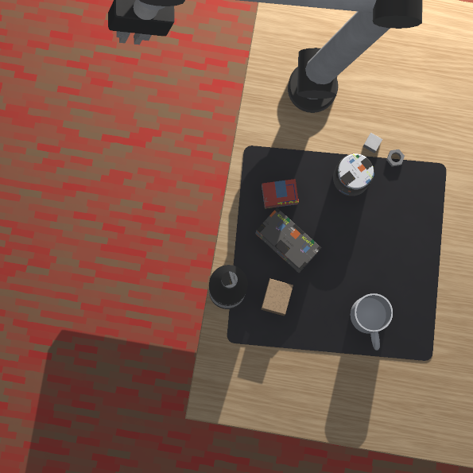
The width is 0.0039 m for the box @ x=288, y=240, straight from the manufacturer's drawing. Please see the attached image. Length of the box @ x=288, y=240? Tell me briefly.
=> 0.12 m, roughly.
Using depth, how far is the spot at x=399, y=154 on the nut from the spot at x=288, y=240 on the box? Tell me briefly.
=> About 0.31 m apart.
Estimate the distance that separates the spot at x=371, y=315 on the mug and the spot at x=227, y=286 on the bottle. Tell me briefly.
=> Around 0.43 m.
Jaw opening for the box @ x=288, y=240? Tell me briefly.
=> I think there's been a mix-up: it looks like 0.07 m, not 0.0039 m.
